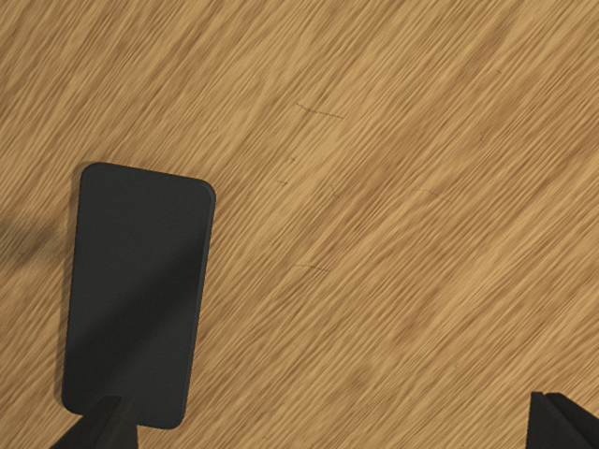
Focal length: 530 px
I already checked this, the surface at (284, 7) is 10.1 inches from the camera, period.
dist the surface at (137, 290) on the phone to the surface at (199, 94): 4.2 inches
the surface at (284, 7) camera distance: 10.1 inches
